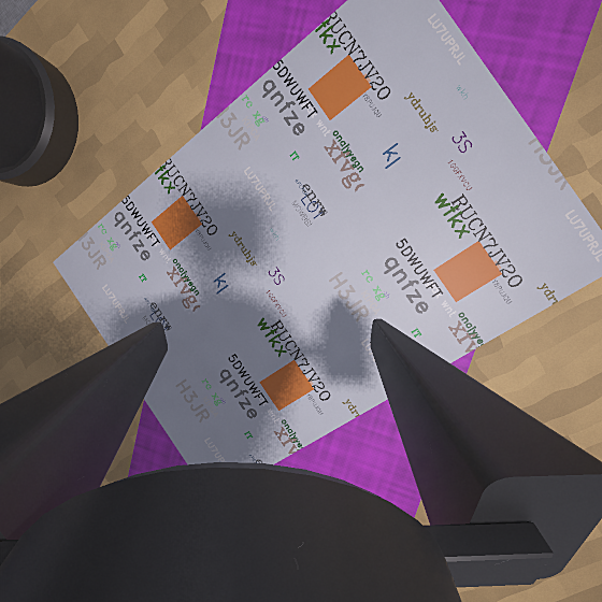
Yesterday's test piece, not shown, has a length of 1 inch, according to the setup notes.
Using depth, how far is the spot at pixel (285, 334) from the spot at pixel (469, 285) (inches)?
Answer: 4.5
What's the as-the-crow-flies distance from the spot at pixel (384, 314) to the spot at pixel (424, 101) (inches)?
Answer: 4.9
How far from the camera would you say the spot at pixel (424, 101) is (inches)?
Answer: 6.8
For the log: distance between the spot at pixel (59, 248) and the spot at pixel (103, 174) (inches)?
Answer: 2.5
